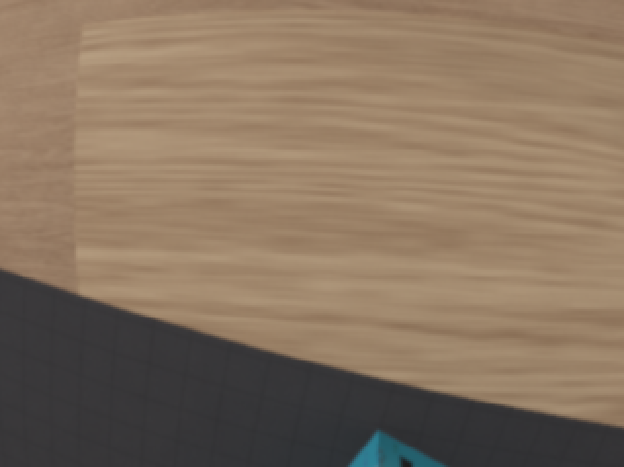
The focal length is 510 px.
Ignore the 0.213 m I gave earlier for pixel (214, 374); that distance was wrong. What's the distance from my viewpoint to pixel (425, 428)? 0.252 m
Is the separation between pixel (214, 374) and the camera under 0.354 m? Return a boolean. True
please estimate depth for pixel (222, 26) 0.239 m
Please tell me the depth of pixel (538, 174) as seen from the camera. 0.23 m
